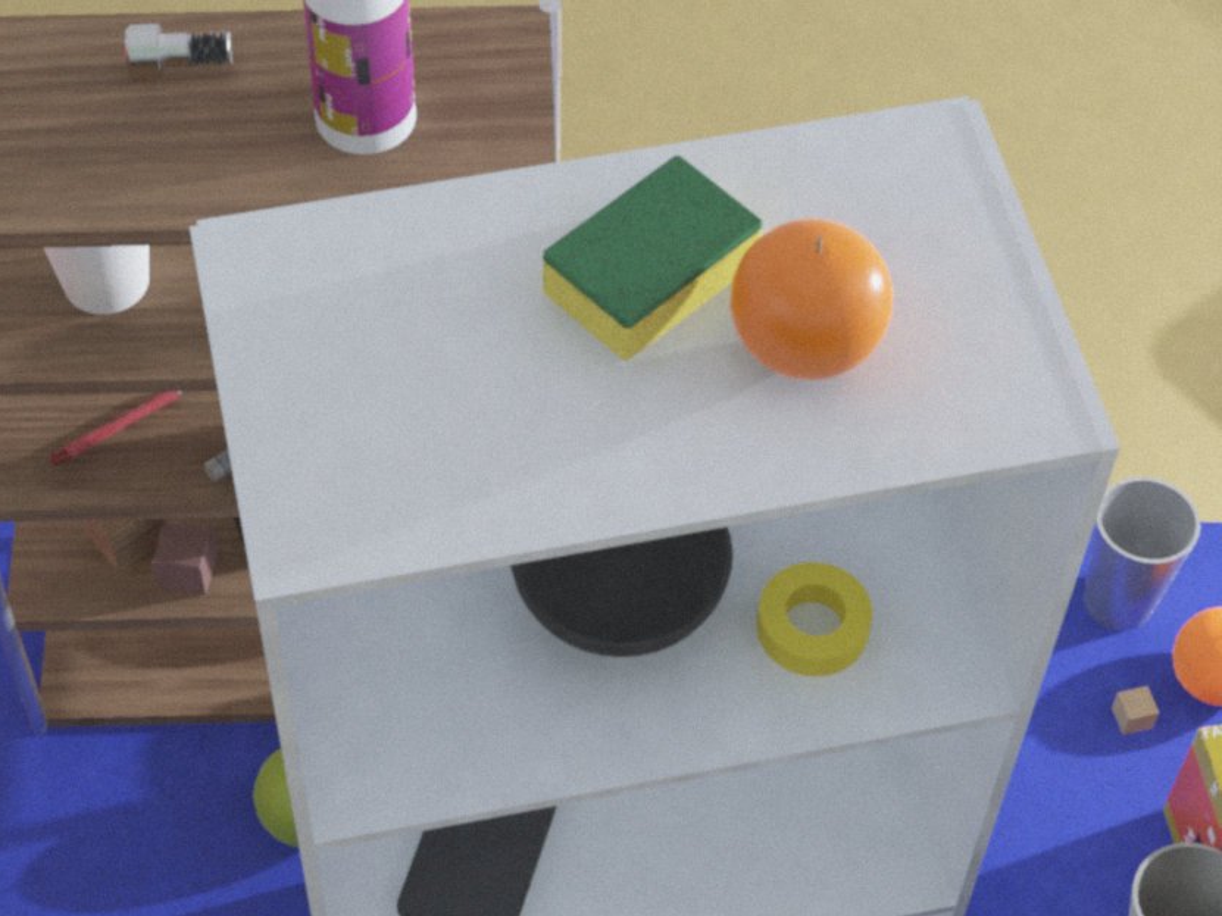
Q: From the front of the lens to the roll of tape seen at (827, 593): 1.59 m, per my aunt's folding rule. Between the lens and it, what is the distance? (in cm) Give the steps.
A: Depth = 159.0 cm (given)
There's nothing to calculate: the depth is 159.0 cm.
